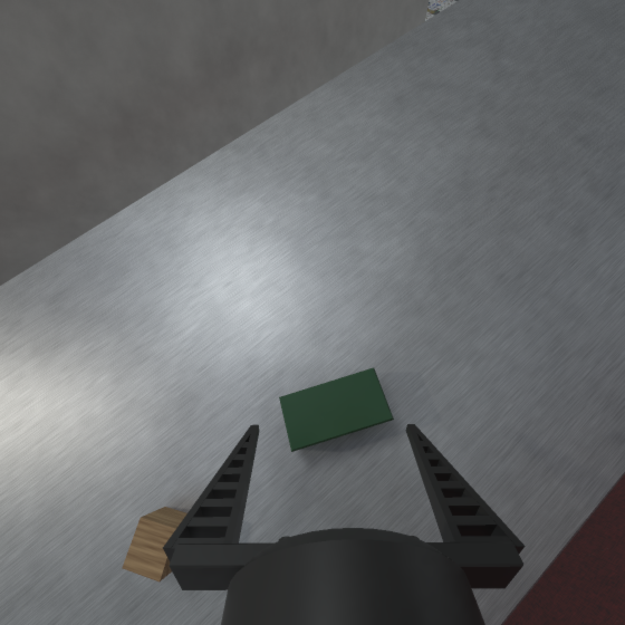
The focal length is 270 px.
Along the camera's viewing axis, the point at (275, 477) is 208 millimetres out.
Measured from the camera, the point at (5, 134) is 343 millimetres away.
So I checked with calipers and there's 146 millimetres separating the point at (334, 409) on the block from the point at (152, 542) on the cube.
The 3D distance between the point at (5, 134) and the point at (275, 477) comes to 521 millimetres.
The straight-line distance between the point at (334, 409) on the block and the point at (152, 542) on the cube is 146 millimetres.
